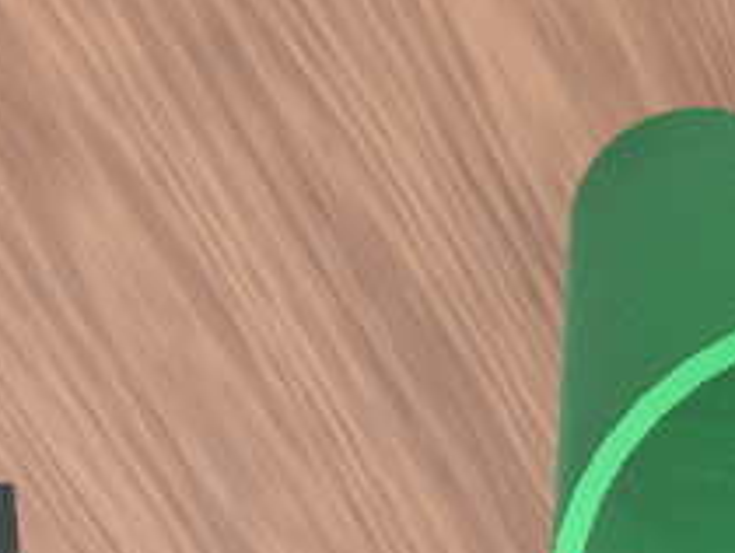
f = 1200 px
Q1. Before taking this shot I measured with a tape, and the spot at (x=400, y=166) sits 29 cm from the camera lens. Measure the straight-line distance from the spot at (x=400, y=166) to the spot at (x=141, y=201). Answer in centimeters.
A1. 6.4 cm

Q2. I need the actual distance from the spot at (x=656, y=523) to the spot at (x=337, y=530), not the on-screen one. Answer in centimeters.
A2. It comes to 12.2 cm.

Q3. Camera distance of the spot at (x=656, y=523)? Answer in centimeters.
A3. 22.7 cm from the camera.

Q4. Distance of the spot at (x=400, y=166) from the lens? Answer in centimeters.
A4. 29 cm from the camera.

